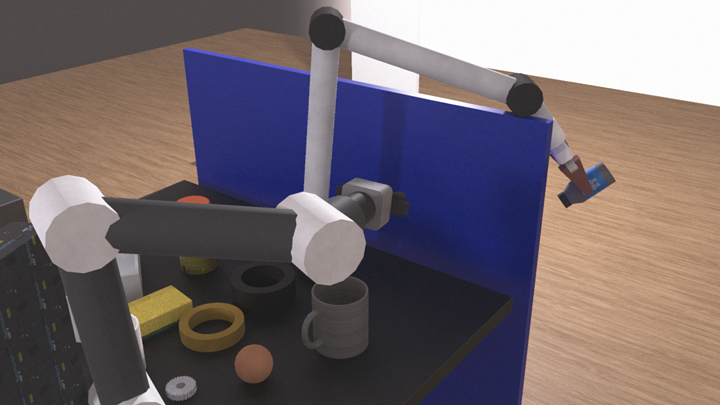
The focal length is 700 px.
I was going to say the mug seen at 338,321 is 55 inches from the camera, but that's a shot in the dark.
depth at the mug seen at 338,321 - 42.4 inches
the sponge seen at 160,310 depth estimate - 46.2 inches
